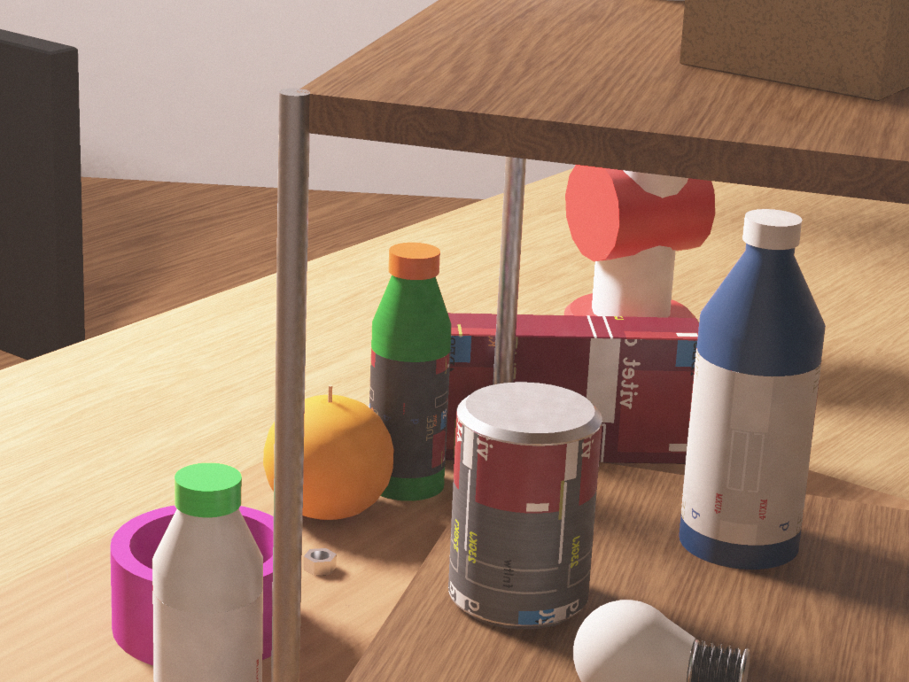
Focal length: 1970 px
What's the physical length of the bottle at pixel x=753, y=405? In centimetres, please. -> Looks like 19.8 centimetres.
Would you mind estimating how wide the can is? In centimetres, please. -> Maybe 7.2 centimetres.
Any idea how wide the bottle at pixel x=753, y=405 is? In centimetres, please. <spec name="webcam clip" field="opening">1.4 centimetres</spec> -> I'd estimate 6.6 centimetres.
